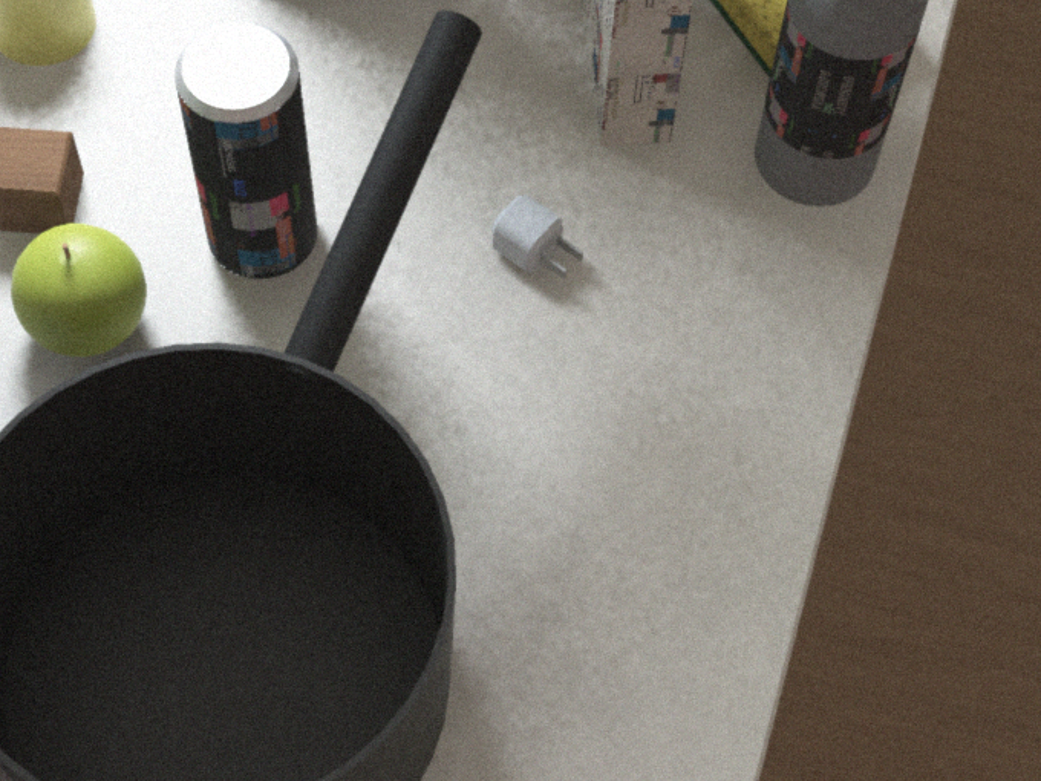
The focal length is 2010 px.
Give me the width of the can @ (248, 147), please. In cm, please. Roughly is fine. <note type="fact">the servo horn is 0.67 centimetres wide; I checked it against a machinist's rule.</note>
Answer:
5
